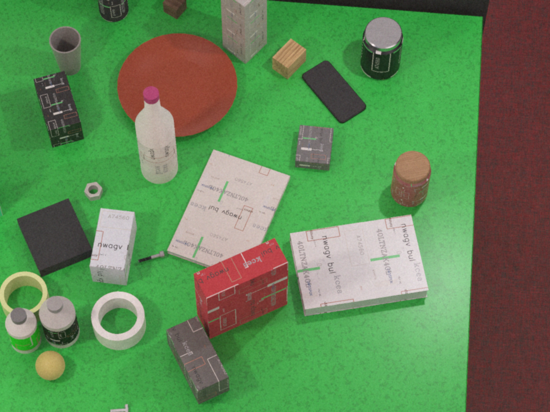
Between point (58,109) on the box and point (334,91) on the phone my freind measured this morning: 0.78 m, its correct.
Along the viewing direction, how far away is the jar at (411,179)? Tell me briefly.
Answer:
4.73 m from the camera.
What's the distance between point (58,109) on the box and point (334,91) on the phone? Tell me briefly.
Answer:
0.78 m, as you mentioned.
